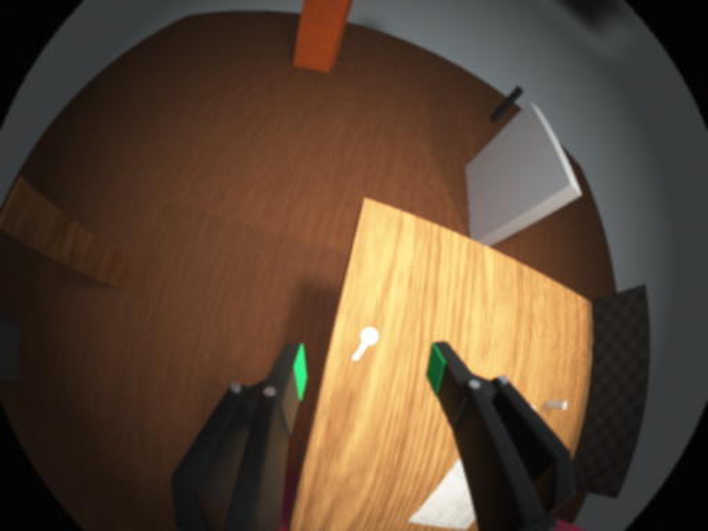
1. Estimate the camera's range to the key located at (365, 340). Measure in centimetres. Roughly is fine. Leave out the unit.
35
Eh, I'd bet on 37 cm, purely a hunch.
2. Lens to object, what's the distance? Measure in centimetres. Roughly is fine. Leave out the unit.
35
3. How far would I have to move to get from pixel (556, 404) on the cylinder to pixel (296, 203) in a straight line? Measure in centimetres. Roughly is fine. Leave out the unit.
131
